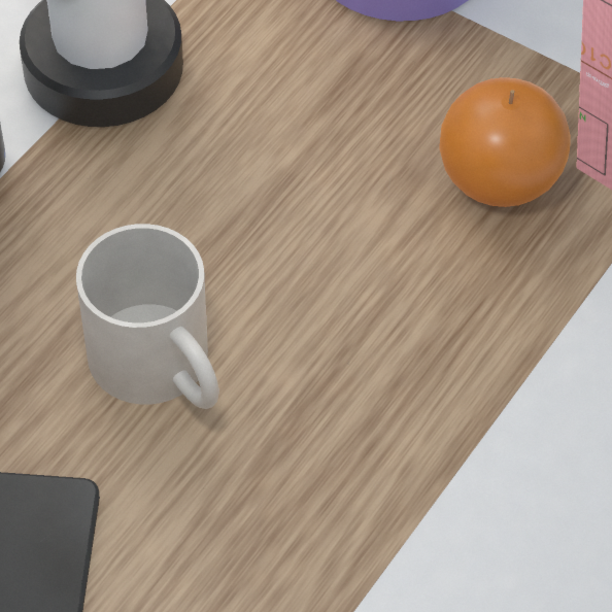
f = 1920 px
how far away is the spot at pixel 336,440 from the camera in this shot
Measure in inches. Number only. 43.6
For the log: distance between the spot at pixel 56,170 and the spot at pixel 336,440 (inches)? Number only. 10.5
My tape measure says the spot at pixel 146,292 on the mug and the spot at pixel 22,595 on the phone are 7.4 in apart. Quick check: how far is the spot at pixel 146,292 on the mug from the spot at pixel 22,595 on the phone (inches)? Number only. 7.4
